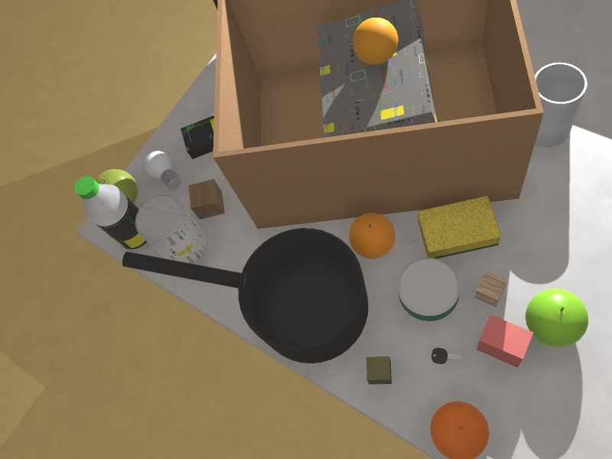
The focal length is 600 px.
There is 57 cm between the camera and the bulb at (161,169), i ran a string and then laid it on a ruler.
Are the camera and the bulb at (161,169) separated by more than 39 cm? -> Yes.
